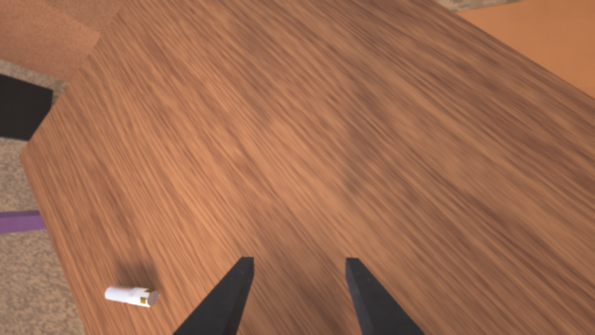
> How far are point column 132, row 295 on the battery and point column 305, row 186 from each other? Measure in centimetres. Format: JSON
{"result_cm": 15.1}
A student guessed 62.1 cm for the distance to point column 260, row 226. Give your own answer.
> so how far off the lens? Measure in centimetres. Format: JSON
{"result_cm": 14.9}
